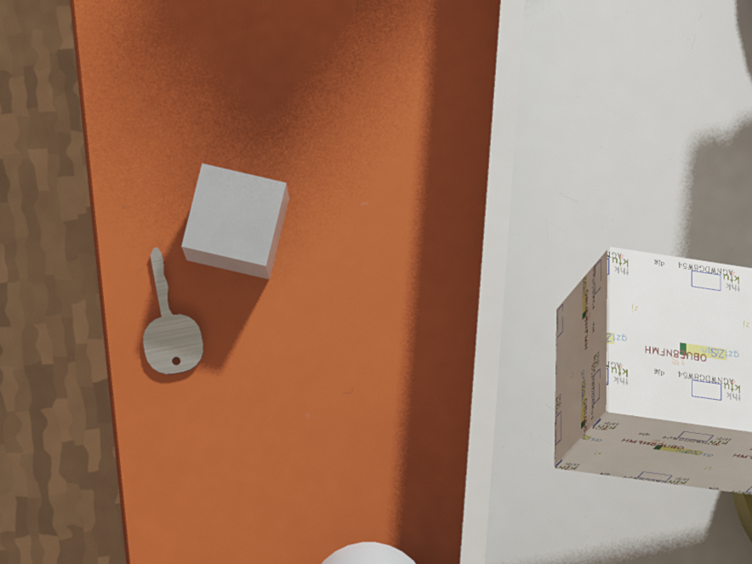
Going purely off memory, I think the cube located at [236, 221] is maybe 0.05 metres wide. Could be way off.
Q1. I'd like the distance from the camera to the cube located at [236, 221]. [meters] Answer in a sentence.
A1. The camera is 1.68 metres from the cube located at [236, 221].

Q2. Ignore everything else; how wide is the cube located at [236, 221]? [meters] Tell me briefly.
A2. The cube located at [236, 221]: about 0.04 metres.

